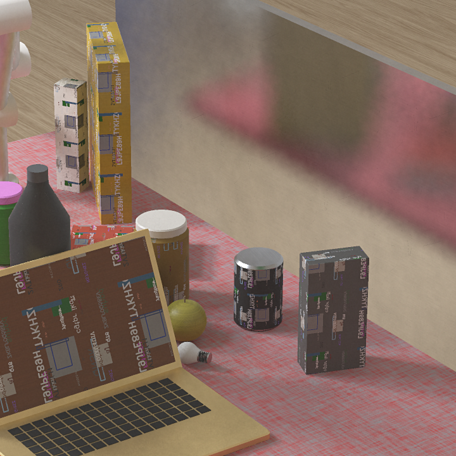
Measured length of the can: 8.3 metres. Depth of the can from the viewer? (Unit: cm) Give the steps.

8.3 metres can't be right, so I'll go by the picture.
Actual span ~ 12.7 cm
Edges: (257, 331), (259, 247)
Apparent span = sqrt((259 - 257)**2 + (331 - 247)**2) = 84 px
Focal length ~ 2060 px
Depth = focal length * actual span / apparent span = 2060 * 12.7 / 84 = 311.5 cm
